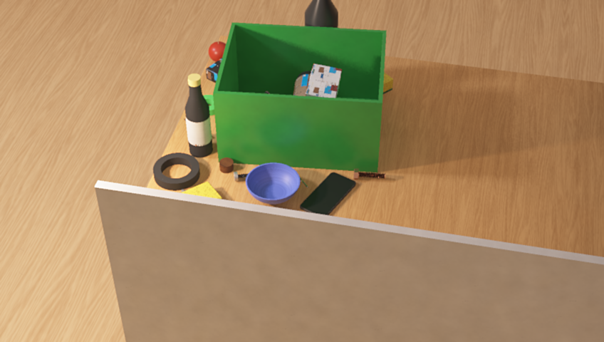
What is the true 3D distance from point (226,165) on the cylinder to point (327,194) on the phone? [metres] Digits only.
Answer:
0.27
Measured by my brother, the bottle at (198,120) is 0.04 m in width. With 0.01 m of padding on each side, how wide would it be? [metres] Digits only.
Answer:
0.06
